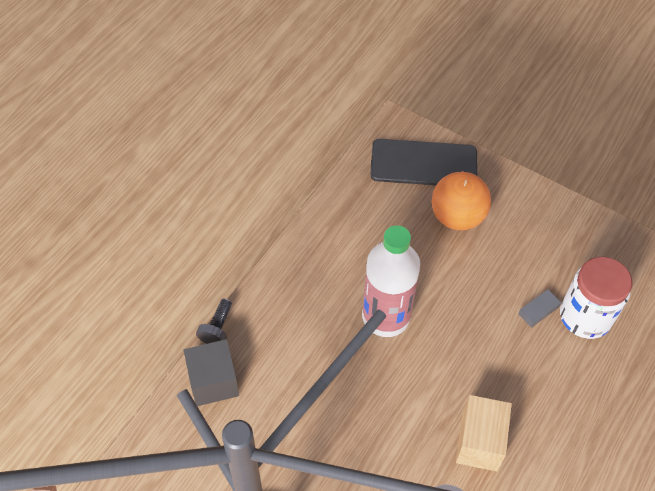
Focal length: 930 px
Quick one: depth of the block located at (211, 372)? 1.095 m.
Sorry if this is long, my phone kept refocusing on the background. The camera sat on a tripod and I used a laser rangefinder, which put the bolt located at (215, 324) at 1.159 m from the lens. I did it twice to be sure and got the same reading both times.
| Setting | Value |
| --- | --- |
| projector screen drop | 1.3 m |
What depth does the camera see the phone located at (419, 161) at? 1.319 m.
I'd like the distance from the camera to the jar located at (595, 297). 1.101 m.
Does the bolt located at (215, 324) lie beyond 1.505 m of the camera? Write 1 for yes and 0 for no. 0
